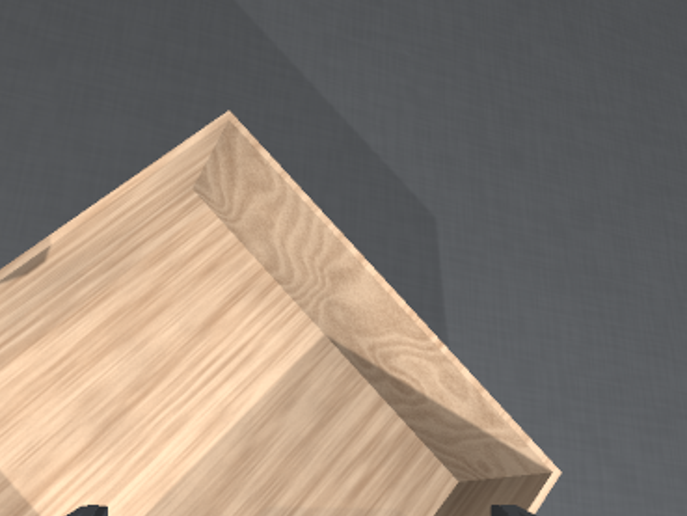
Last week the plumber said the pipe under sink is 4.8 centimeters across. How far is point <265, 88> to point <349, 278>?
~13.3 centimeters
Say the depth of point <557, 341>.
~38.2 centimeters
